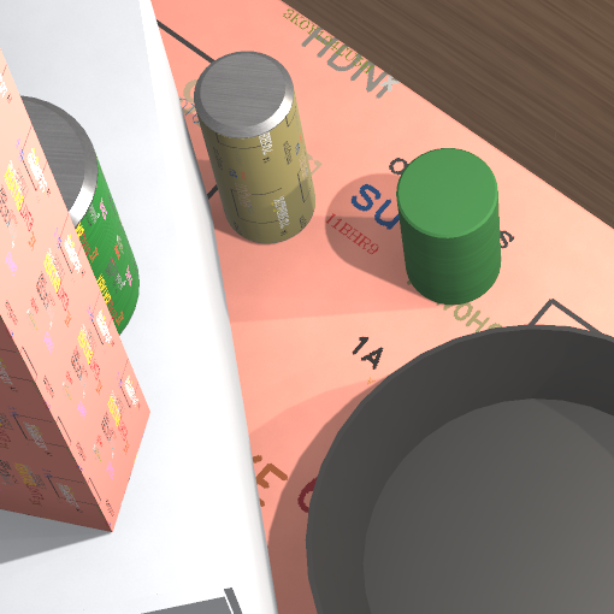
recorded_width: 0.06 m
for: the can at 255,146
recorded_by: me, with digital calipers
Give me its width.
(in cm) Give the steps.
Real size: about 6.0 cm, as given
So the width is 6.0 cm.
